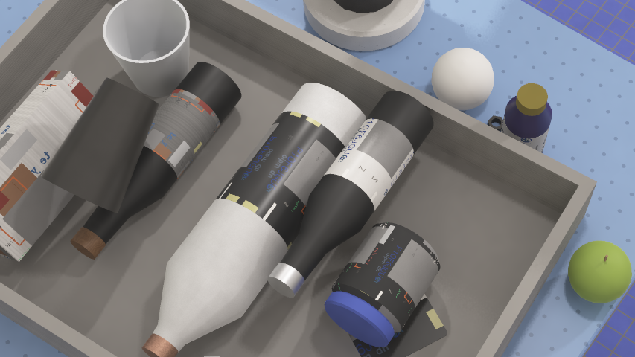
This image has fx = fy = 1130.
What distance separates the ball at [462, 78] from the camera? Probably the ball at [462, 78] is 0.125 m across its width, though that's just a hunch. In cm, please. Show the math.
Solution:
Actual size ≈ 6.4 cm
Edge pixels: (436, 64), (490, 91)
Size in pixels = √((490 − 436)² + (91 − 64)²) = 60 px
Distance = focal length × actual size ÷ size in pixels = 1130 × 6.4 ÷ 60 = 120.5 cm
